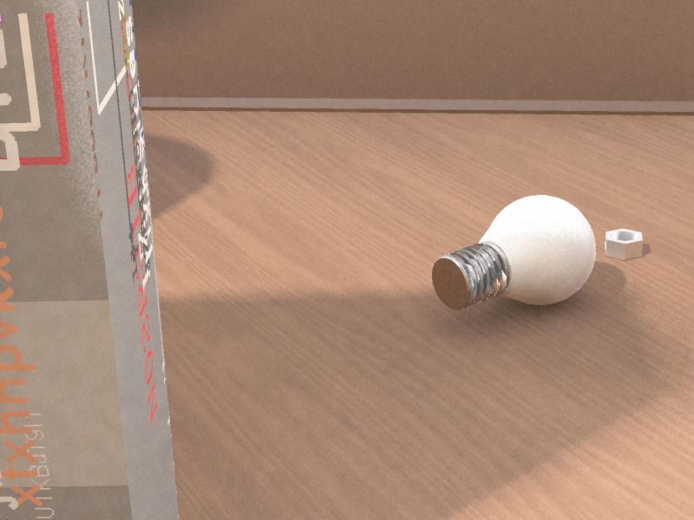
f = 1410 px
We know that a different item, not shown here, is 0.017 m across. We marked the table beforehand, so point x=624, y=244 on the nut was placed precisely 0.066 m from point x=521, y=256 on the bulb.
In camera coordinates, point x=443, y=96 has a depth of 0.647 m.
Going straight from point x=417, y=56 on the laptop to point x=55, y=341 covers 0.39 m.
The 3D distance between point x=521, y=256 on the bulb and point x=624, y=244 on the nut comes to 0.066 m.
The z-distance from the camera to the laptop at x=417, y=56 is 0.626 m.
